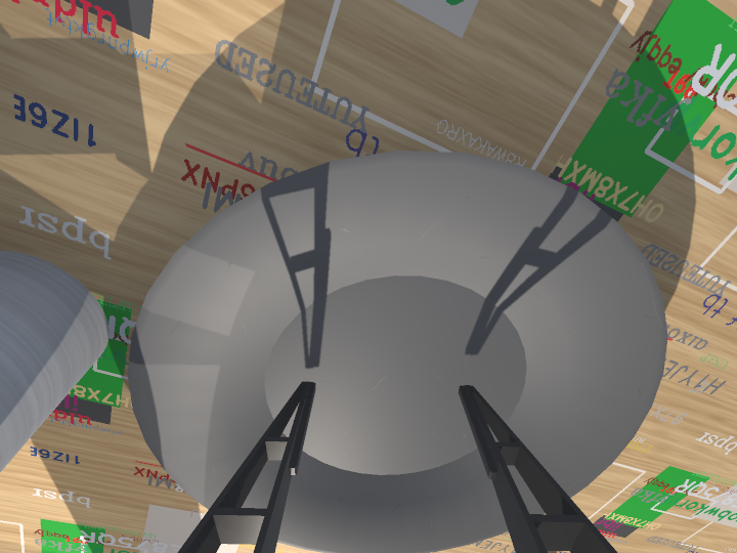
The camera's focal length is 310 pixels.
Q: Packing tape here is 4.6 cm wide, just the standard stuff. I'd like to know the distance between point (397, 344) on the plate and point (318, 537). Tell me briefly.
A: The distance is about 12.2 cm.
